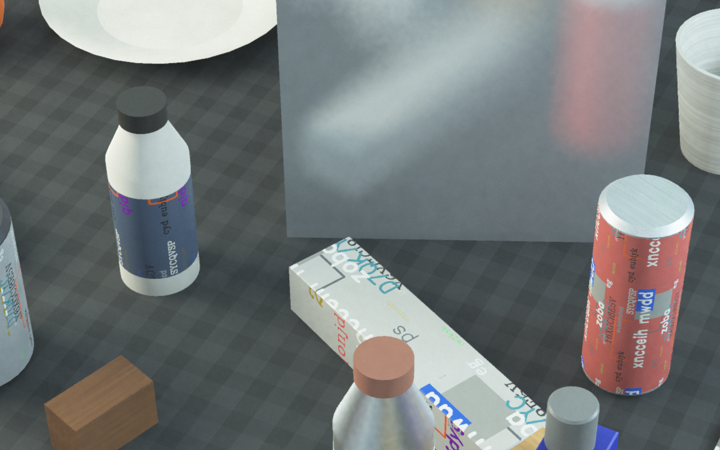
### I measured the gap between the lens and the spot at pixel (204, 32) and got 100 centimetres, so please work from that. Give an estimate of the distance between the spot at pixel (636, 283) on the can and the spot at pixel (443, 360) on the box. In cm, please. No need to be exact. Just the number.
9

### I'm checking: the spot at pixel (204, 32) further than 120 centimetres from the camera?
No

